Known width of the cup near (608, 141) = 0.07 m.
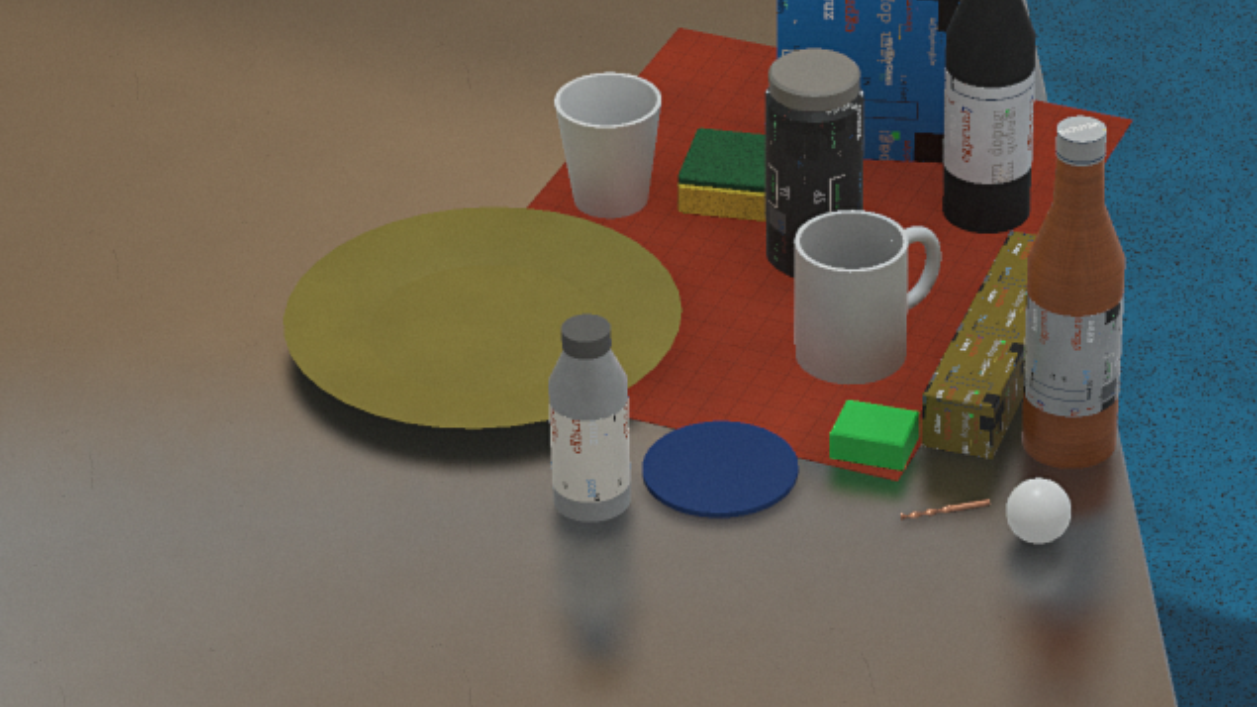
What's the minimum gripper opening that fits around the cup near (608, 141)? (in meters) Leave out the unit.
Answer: 0.07
